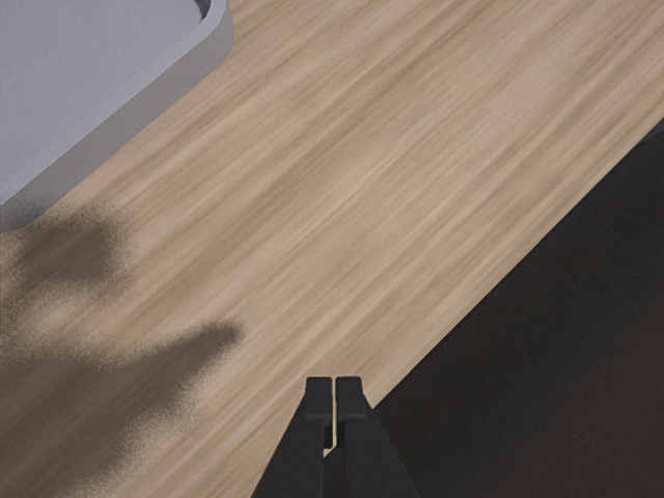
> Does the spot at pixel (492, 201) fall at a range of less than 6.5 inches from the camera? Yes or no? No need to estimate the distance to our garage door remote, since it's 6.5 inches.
No
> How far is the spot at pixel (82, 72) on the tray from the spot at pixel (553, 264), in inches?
15.6
